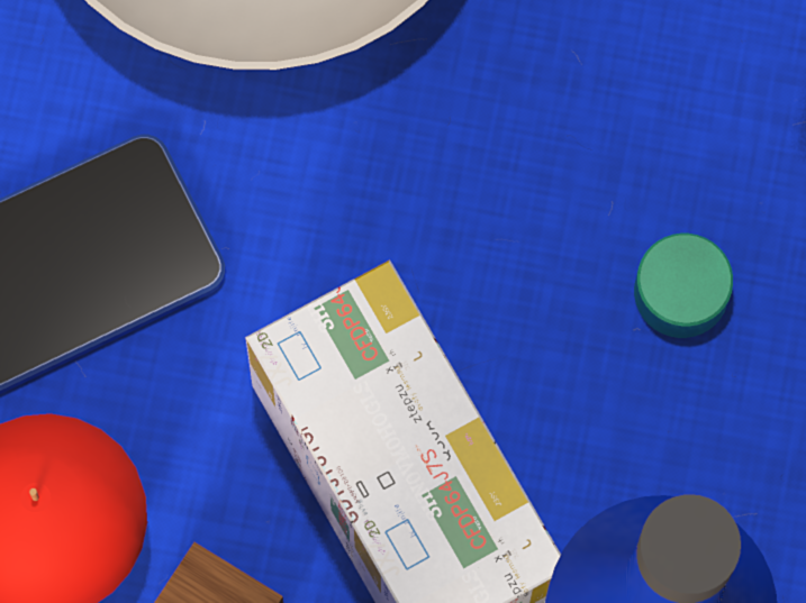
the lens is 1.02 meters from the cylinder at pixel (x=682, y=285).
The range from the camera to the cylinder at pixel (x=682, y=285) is 1.02 meters.
